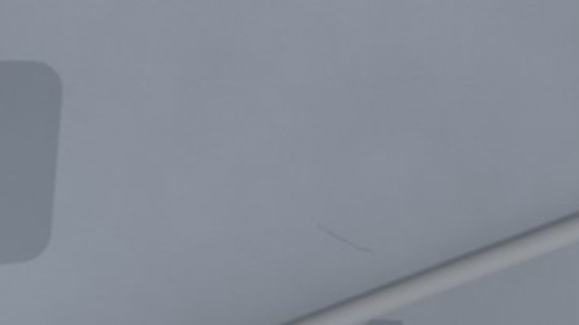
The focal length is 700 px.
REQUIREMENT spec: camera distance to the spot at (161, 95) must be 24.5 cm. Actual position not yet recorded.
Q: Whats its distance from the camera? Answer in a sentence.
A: The depth is 13.8 cm.
